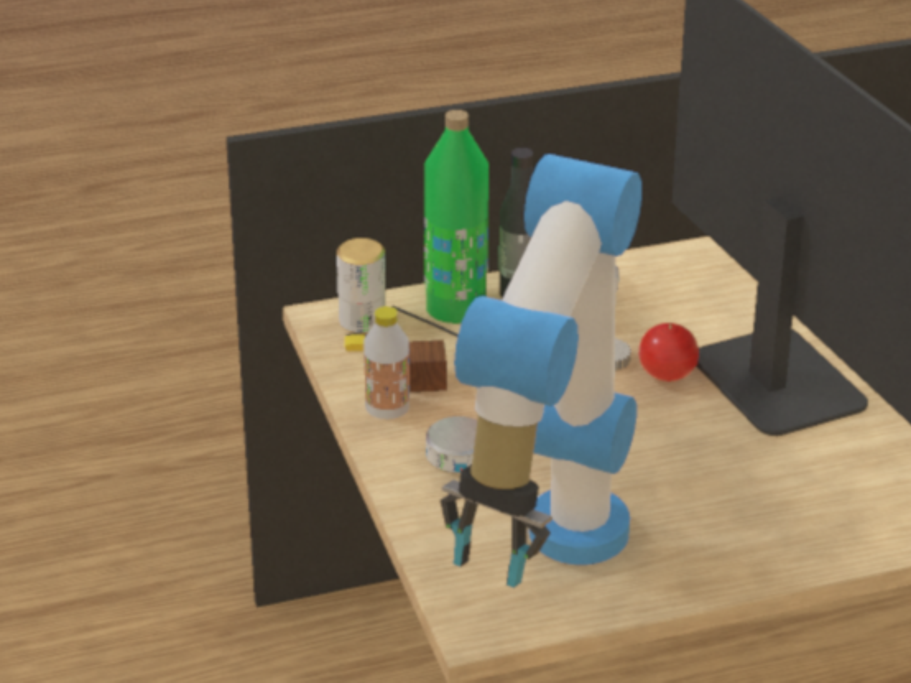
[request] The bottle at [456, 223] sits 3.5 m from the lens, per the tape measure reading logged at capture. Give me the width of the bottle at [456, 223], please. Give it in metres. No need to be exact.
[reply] 0.1 m.
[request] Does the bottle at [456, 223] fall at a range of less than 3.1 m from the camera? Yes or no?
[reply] No.
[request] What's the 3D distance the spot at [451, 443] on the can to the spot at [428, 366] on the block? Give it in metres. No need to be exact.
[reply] 0.2 m.
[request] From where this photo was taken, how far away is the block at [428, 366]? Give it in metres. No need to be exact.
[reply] 3.4 m.
